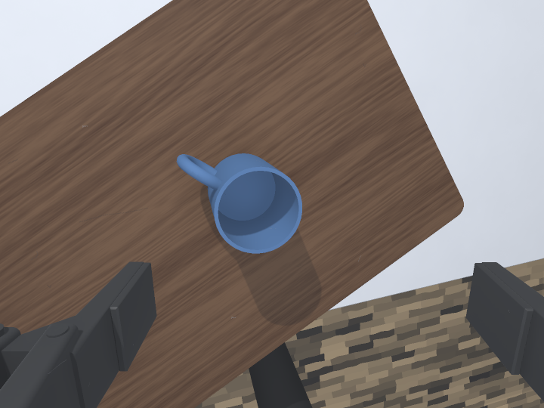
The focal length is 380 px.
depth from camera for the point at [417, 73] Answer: 15.2 inches
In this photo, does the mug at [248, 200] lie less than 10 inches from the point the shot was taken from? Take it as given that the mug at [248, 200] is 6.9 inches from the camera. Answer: yes
